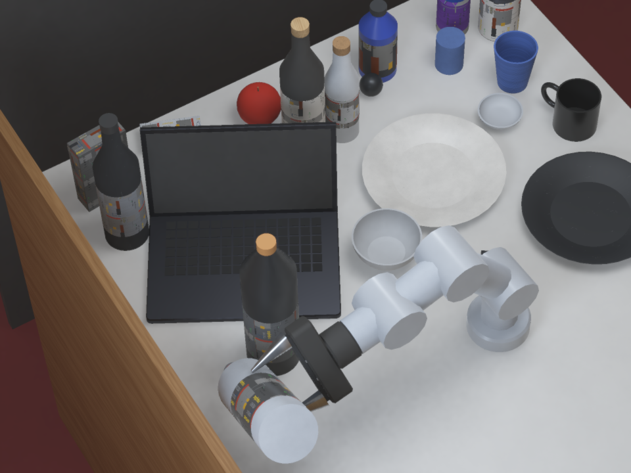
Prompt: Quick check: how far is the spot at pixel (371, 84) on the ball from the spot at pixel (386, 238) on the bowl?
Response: About 0.32 m.

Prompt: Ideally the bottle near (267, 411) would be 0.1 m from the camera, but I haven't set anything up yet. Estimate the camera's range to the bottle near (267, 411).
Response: About 2.67 m.

